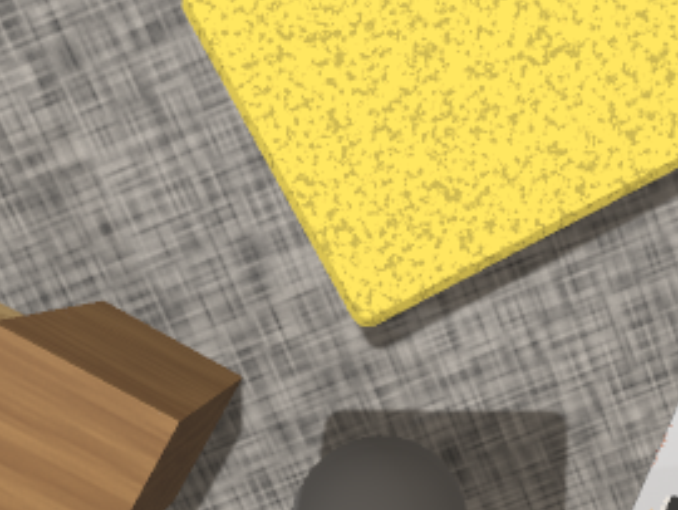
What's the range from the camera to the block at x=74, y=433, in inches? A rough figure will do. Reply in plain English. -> Depth: 5 inches.
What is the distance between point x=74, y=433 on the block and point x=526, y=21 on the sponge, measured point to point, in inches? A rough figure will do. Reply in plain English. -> roughly 5 inches
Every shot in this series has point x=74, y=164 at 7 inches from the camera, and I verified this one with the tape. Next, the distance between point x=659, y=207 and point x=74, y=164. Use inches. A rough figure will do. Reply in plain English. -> Straight line: 6 inches.
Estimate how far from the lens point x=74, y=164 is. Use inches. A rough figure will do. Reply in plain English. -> That's given as 7 inches.
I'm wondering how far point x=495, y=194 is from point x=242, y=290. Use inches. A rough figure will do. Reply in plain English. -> I get 3 inches.
